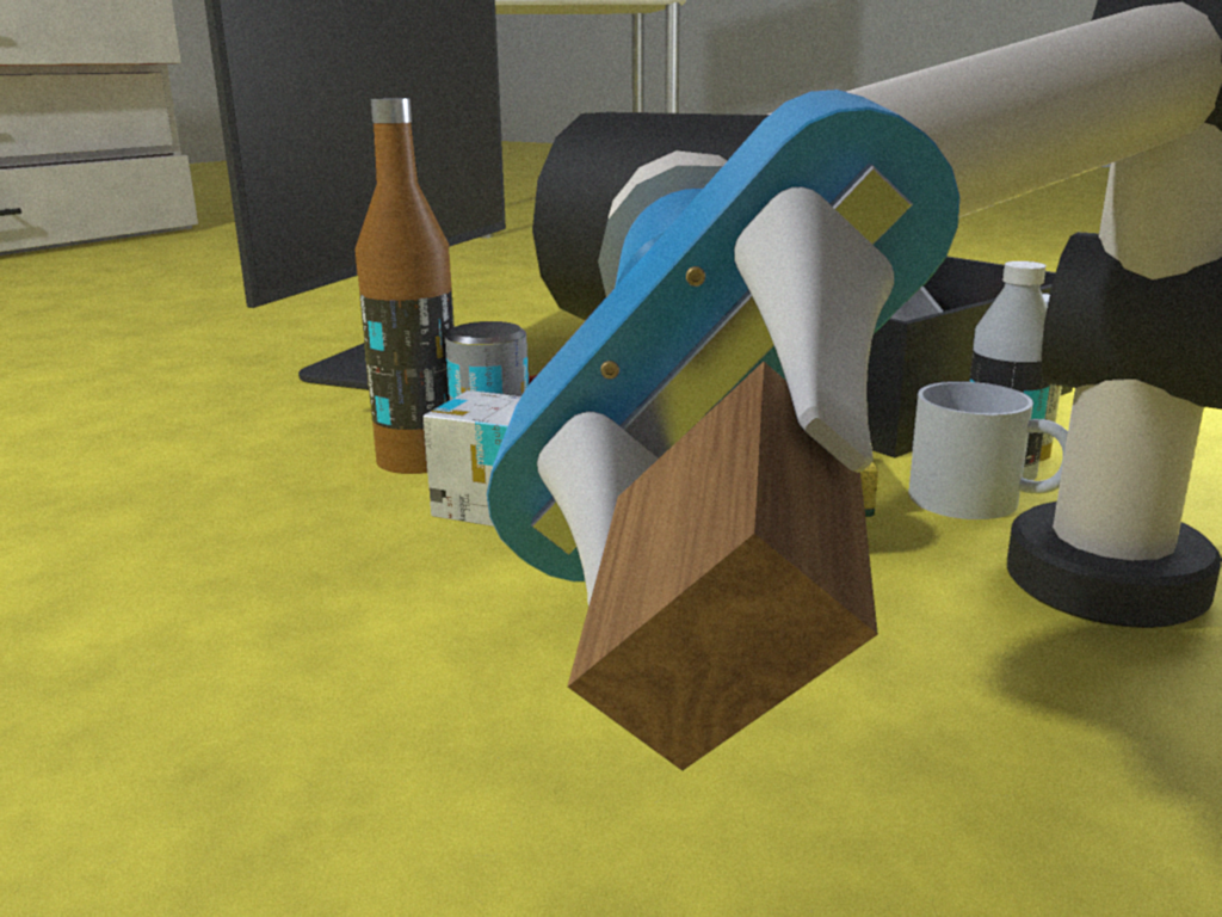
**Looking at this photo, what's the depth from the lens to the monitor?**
100.9cm

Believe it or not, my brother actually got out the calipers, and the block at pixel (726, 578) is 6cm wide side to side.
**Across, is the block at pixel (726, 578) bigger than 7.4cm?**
No

